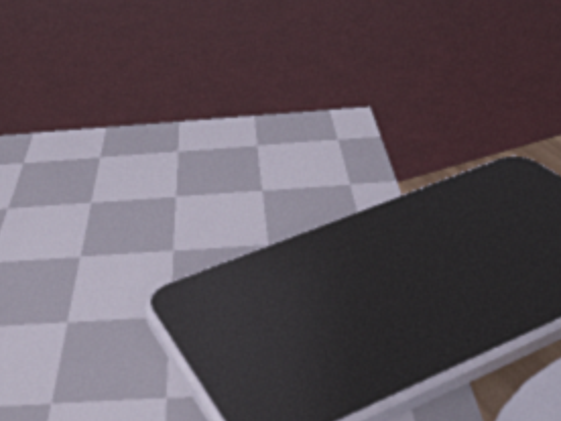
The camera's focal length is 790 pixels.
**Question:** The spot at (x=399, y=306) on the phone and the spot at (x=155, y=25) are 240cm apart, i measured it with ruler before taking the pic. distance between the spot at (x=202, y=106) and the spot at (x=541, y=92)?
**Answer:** 83.7cm

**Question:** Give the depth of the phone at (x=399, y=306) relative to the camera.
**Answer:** 22.2cm

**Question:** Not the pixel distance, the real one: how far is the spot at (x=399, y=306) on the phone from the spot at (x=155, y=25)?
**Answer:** 240cm

